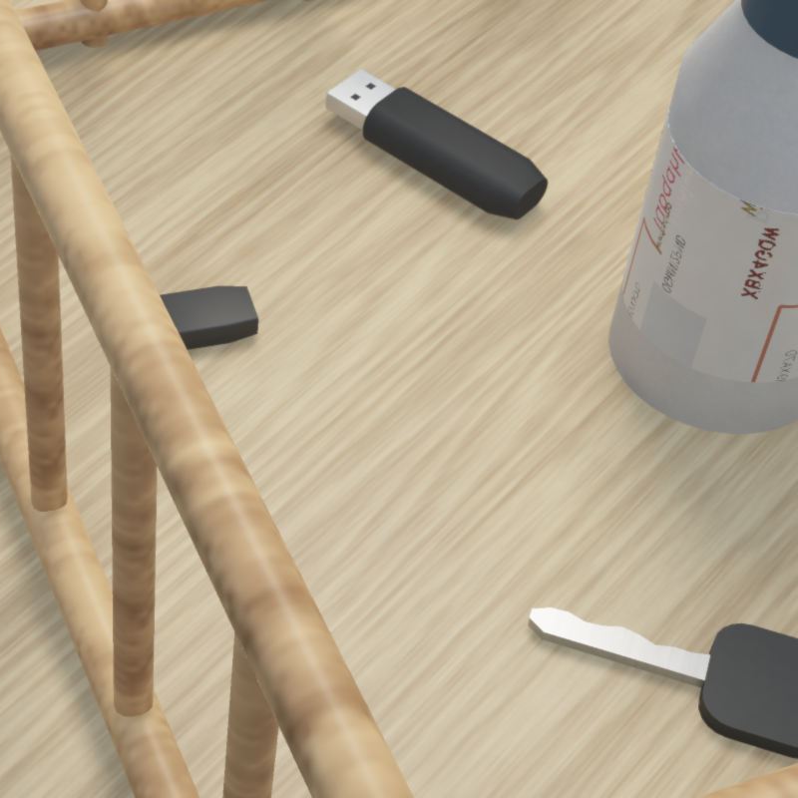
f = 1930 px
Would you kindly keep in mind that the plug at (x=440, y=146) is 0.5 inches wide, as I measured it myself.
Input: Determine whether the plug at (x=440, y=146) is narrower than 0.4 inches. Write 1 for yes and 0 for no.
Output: 0
